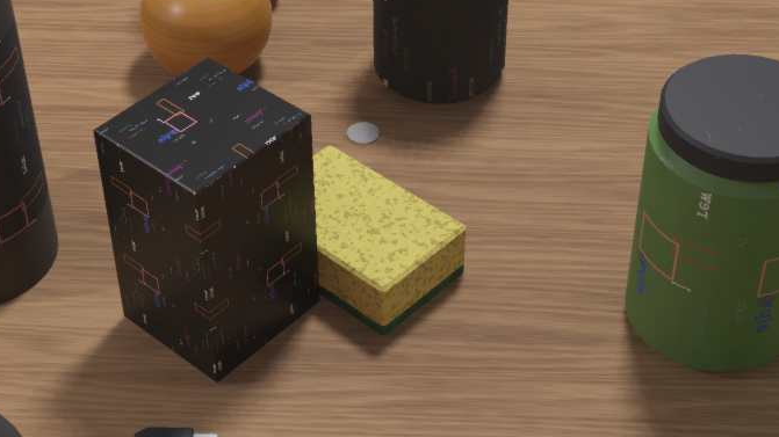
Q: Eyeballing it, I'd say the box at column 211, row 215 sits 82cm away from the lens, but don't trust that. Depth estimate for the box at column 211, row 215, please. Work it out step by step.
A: Physical size ≈ 10.2 cm
Edge pixels: (110, 236), (314, 203)
Apparent size = √((314 - 110)² + (236 - 203)²) = 207 px
Focal length ≈ 1540 px
Distance = focal length · physical size / apparent size = 1540 · 10.2 / 207 = 75.9 cm
